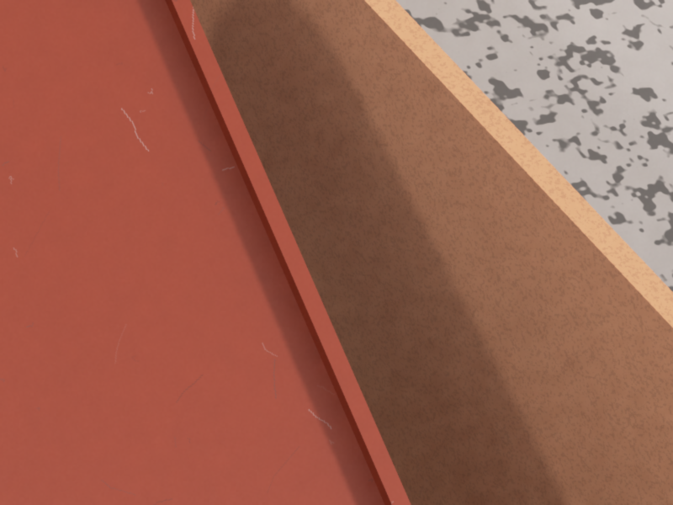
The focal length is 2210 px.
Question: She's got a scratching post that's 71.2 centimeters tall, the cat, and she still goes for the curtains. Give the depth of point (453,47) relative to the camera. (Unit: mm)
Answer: ~803 millimetres

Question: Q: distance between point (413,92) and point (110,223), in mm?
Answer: ~78 millimetres

